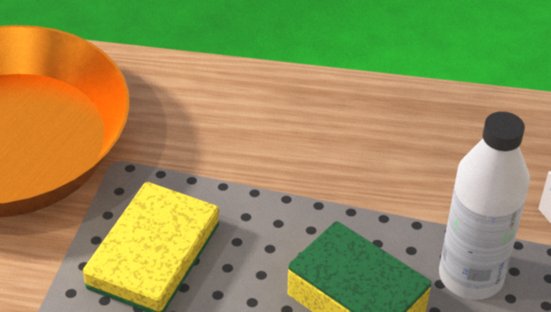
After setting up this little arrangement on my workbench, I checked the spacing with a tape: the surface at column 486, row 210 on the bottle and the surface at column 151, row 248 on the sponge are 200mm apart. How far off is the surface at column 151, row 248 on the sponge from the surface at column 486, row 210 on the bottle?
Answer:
200mm
